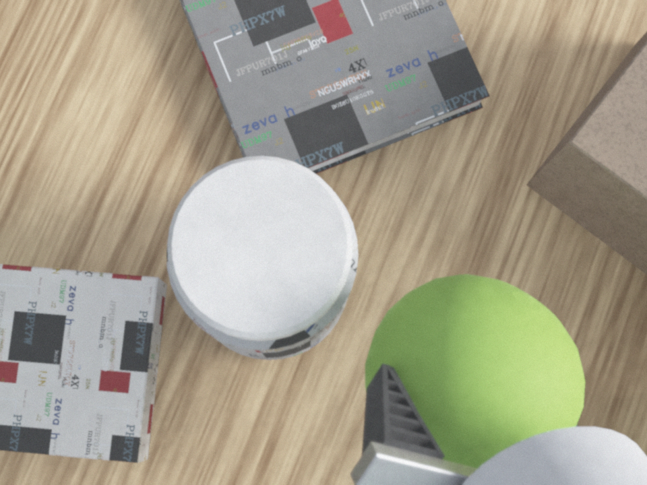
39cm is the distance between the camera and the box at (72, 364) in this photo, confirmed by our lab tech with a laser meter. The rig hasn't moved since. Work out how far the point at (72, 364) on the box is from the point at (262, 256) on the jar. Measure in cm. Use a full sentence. Going straight from the point at (72, 364) on the box to the point at (262, 256) on the jar covers 12cm.
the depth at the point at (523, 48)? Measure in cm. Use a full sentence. In camera coordinates, the point at (523, 48) has a depth of 45cm.
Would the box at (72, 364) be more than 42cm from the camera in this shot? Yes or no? no
